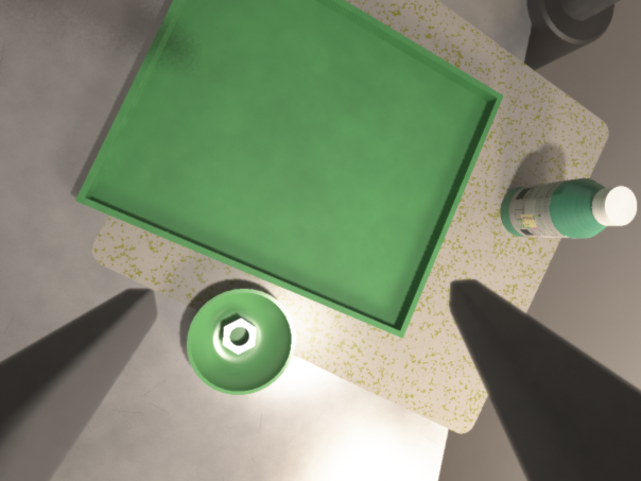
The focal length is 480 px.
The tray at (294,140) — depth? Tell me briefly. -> Along the camera's viewing axis, the tray at (294,140) is 420 millimeters out.
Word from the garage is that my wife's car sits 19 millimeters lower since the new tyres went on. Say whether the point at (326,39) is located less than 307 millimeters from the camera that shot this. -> no
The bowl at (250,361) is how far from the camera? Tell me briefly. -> The bowl at (250,361) is at a depth of 414 millimeters.
